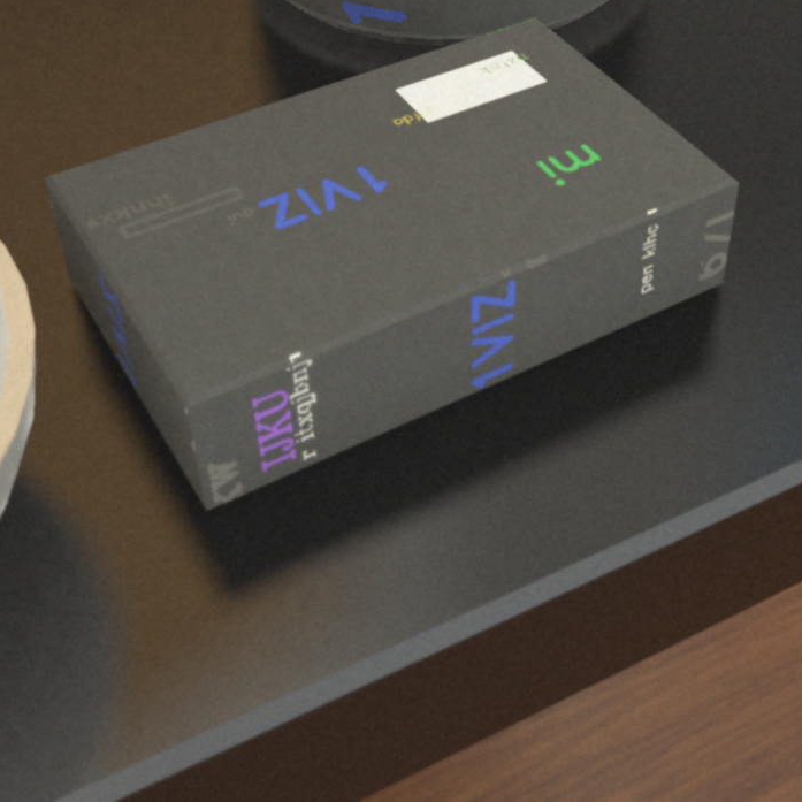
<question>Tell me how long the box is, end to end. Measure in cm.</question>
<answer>close to 8.8 cm</answer>
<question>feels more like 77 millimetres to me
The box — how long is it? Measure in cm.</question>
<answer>Somewhere around 8.8 cm.</answer>
